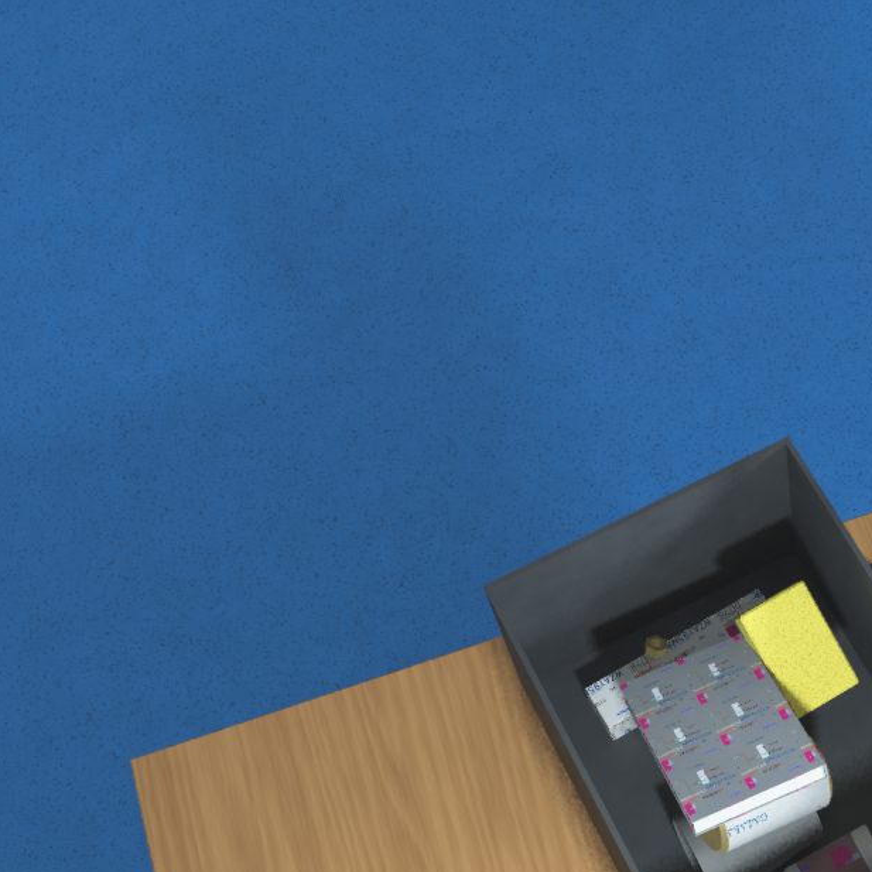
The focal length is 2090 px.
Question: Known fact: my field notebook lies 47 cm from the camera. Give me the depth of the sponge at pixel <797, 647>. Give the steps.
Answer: Real size ≈ 6.6 cm
Edges: (766, 667), (830, 631)
Apparent size = √((830 - 766)² + (667 - 631)²) = 73 px
Distance = focal length × real size / apparent size = 2090 × 6.6 / 73 = 189.0 cm
